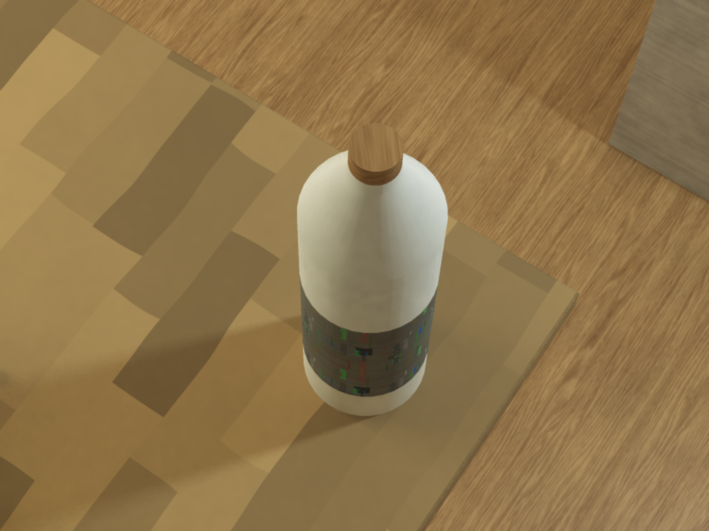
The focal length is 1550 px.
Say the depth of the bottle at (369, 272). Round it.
Somewhere near 88 cm.
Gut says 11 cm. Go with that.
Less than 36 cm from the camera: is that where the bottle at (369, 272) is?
No.
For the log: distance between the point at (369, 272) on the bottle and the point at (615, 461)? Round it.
Around 125 cm.
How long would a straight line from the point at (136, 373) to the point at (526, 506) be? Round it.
It comes to 103 cm.
